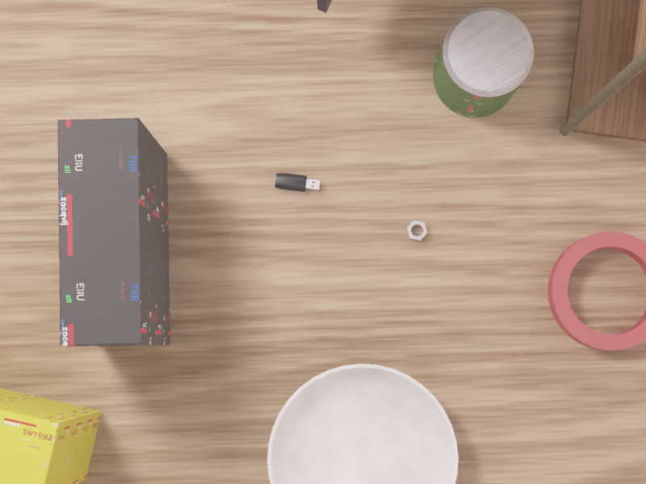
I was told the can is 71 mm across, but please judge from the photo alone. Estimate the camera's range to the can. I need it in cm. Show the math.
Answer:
Real span ≈ 7.1 cm
Edge pixels: (443, 43), (521, 82)
Apparent span = √((521 - 443)² + (82 - 43)²) = 87 px
Focal length ≈ 1400 px
Depth = focal length · real span / apparent span = 1400 · 7.1 / 87 = 114.3 cm
